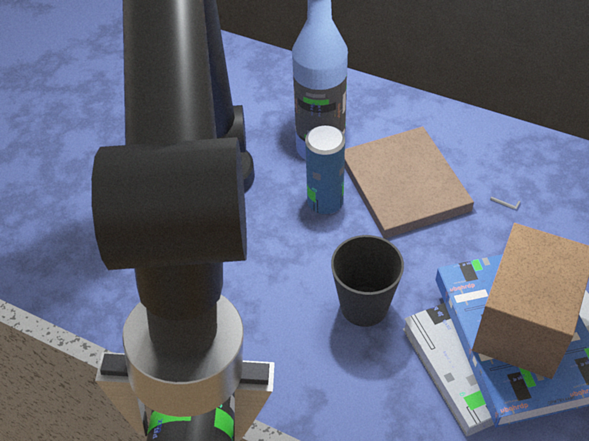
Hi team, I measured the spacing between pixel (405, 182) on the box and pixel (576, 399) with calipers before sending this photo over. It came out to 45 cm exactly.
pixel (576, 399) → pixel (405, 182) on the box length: 45 cm
